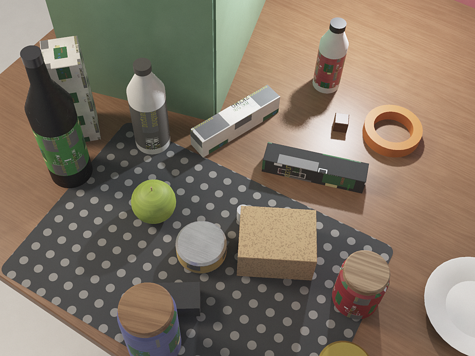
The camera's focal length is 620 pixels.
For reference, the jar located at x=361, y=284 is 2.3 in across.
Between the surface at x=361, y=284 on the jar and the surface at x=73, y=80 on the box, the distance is 18.3 in.
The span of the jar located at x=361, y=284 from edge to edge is 2.3 in.
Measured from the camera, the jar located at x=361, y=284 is 29.1 in away.
